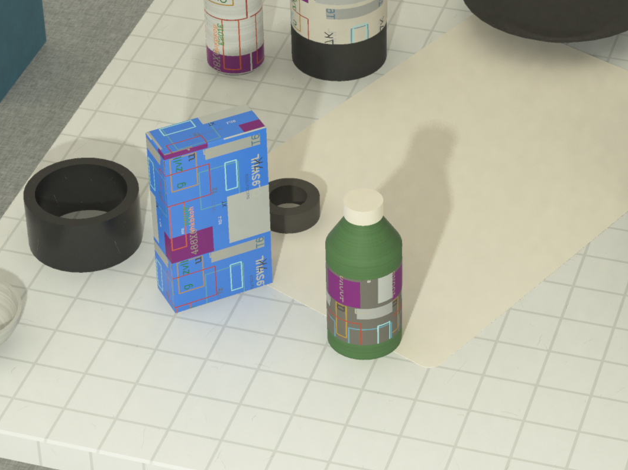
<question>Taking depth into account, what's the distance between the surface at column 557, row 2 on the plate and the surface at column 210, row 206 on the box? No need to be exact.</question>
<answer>~55 cm</answer>
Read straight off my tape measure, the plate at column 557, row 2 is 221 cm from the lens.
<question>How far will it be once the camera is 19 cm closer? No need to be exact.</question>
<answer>202 cm</answer>
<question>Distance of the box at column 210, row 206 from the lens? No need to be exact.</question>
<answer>~181 cm</answer>
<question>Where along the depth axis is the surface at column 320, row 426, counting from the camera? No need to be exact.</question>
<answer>~175 cm</answer>
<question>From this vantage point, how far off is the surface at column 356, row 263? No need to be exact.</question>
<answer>~175 cm</answer>
